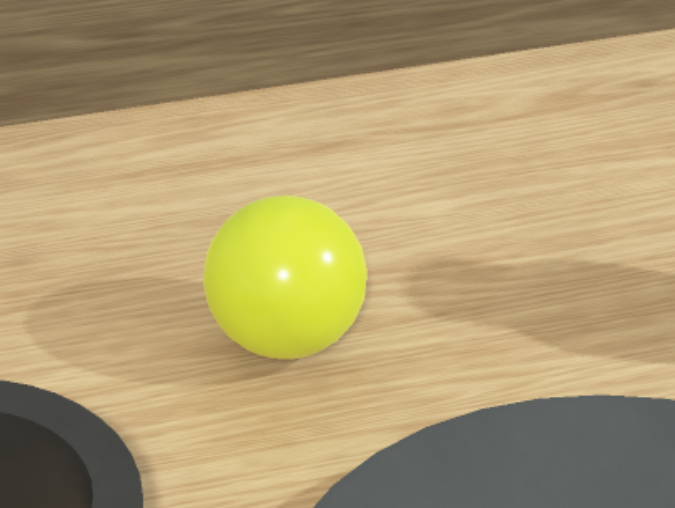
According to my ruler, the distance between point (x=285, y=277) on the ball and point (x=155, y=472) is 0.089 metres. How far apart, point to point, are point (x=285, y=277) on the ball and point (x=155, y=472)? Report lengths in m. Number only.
0.089
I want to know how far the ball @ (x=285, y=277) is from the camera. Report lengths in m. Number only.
0.759
